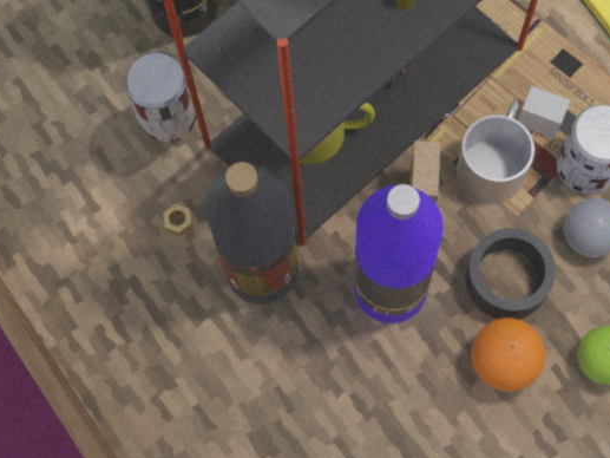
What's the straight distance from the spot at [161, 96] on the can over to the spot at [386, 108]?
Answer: 0.29 m
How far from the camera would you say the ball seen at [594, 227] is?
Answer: 1.36 m
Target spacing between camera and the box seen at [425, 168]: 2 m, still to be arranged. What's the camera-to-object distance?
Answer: 1.36 m
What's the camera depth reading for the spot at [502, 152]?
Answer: 1.46 m
